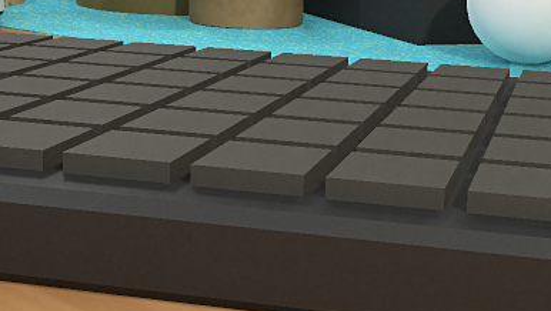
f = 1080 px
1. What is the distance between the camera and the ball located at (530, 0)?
In camera coordinates, the ball located at (530, 0) has a depth of 340 millimeters.
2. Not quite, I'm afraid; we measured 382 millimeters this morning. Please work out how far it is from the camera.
Measured from the camera, the ball located at (530, 0) is 382 millimeters away.
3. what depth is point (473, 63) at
Relative to the camera, point (473, 63) sits at a depth of 406 millimeters.
